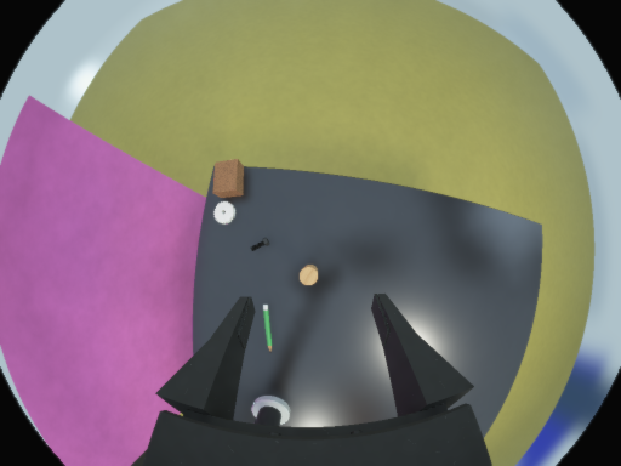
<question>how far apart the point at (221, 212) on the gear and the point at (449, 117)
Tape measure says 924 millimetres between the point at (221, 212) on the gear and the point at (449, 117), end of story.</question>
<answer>924 millimetres</answer>
